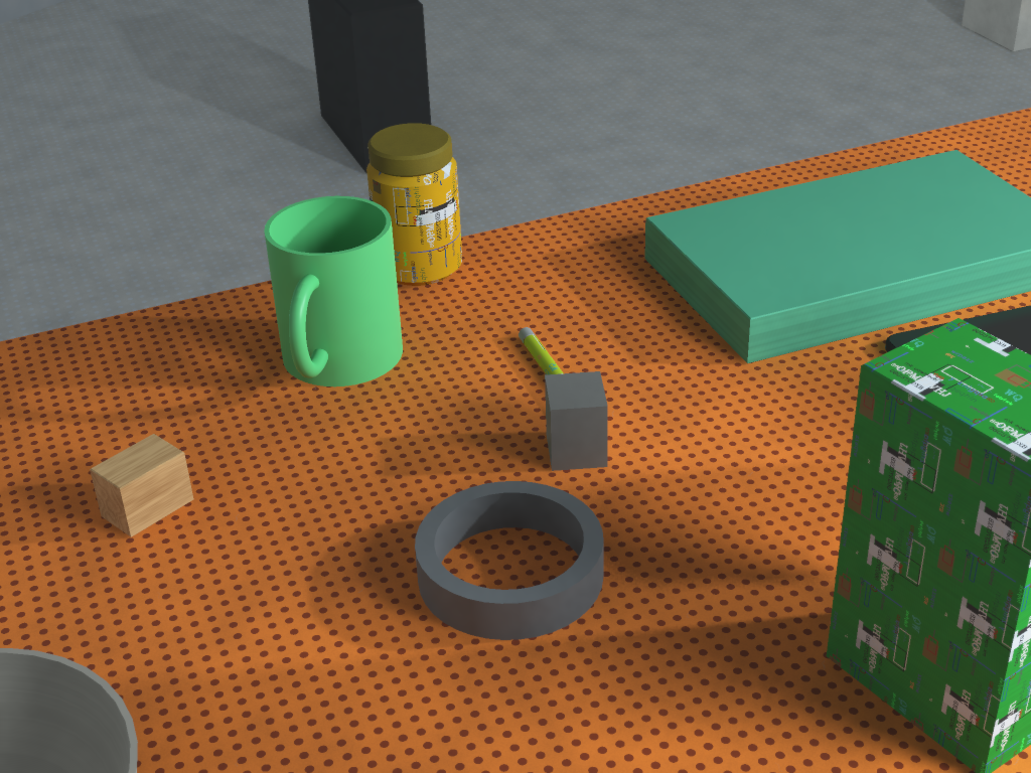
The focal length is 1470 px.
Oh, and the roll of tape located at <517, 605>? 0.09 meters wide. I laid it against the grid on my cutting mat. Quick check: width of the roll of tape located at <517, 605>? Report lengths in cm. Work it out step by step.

Actual size = 9.0 cm (as stated)
No estimate is needed, so the answer is 9.0 cm.
